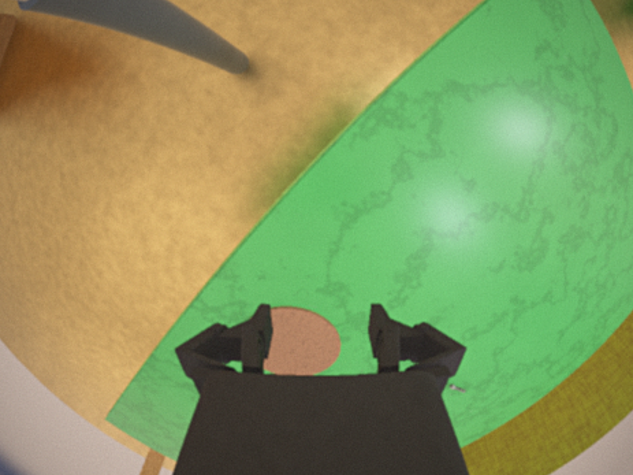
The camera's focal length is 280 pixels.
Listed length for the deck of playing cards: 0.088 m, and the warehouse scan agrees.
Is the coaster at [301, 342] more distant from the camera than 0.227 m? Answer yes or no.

Yes

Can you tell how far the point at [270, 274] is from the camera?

0.242 m

